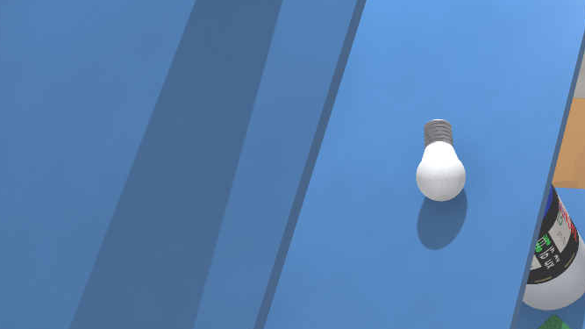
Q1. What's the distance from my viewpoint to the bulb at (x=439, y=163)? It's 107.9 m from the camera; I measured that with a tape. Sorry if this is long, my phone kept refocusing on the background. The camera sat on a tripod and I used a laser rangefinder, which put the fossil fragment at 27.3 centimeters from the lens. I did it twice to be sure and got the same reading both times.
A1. I think there's been a mix-up: it looks like 107.9 centimeters, not 107.9 m.

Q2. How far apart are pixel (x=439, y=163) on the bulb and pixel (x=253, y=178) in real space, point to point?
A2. Approx. 27.9 centimeters

